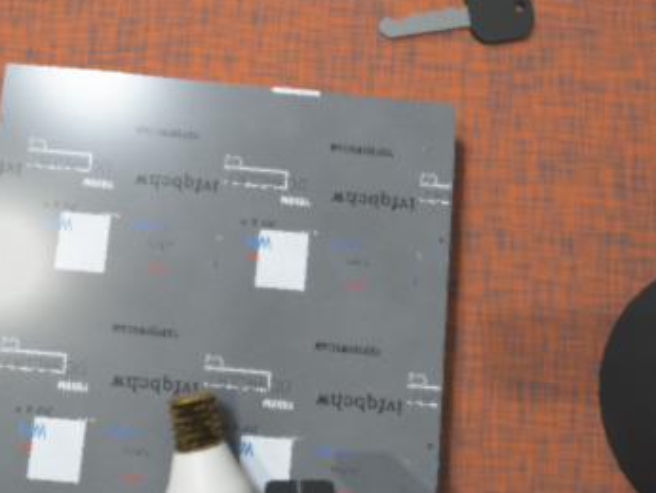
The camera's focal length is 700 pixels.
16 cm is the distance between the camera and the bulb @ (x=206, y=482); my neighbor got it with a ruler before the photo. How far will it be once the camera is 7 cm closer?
That comes to 9 cm.
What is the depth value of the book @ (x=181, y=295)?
Depth: 18.1 cm.
